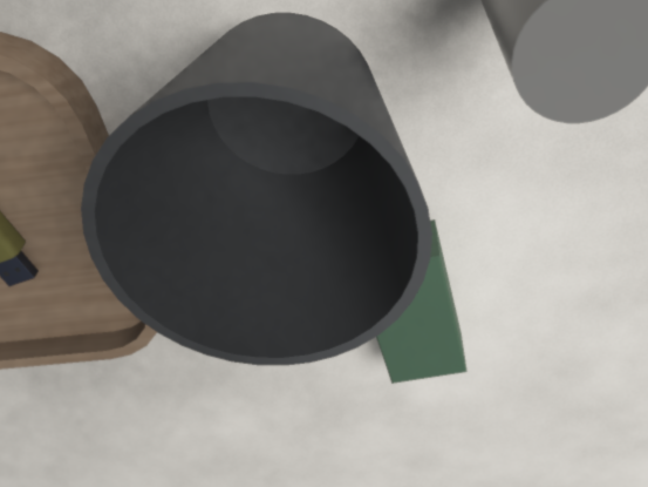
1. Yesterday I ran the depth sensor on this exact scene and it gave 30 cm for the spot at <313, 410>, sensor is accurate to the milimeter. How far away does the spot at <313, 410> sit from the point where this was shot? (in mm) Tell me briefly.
300 mm.
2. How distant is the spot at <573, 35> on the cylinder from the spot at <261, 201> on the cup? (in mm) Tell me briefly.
It comes to 118 mm.
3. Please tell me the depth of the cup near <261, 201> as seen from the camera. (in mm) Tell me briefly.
213 mm.
